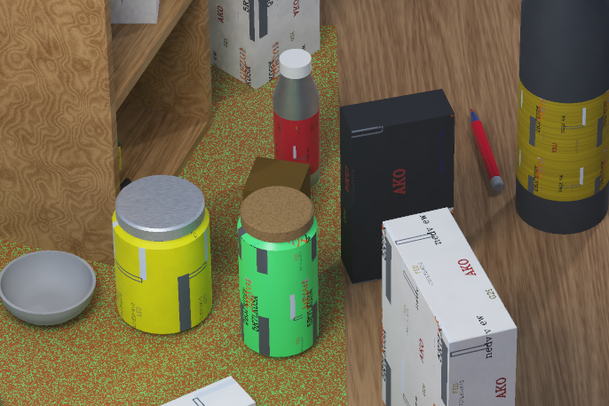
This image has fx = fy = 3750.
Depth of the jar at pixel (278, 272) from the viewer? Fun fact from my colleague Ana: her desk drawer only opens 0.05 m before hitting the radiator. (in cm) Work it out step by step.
Actual size ≈ 7.0 cm
Opposite edges: (238, 272), (317, 270)
Apparent size = √((317 - 238)² + (272 - 270)²) = 79 px
Depth = focal length × actual size / apparent size = 3750 × 7.0 / 79 = 332.3 cm
